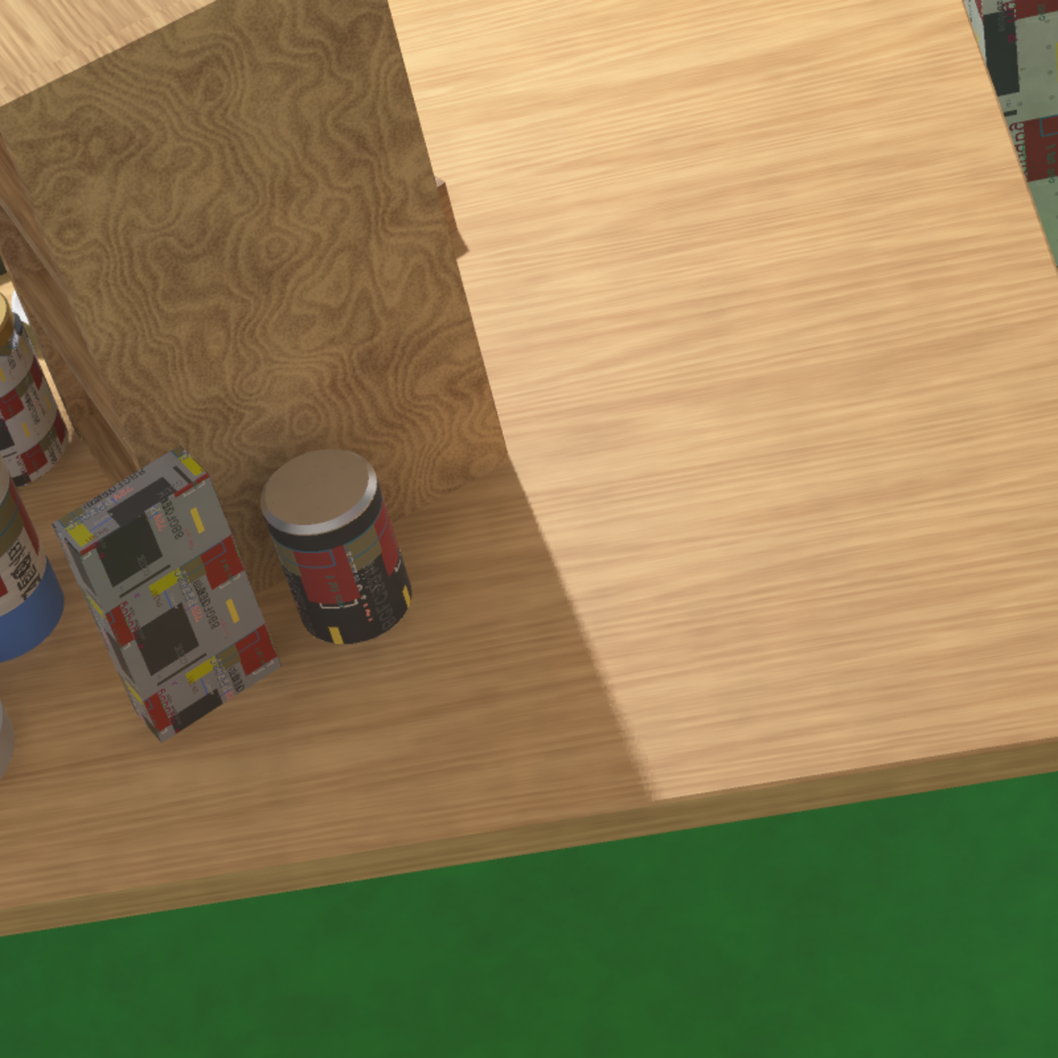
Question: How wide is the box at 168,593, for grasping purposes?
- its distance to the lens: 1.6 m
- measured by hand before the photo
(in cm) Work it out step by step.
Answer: Distance from the camera = 160.0 cm (from the question)
Edge pixels: (97, 626), (241, 562)
Apparent size = sqrt((241 - 97)**2 + (626 - 562)**2) = 158 px
Focal length ~ 2560 px
Actual size = distance from the camera * apparent size / focal length = 160.0 * 158 / 2560 = 9.9 cm
